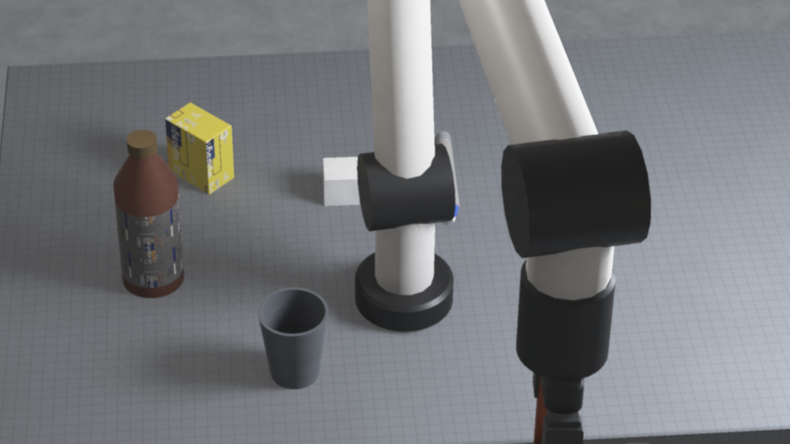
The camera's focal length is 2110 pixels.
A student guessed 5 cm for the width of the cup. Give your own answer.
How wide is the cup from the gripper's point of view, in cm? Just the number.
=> 6
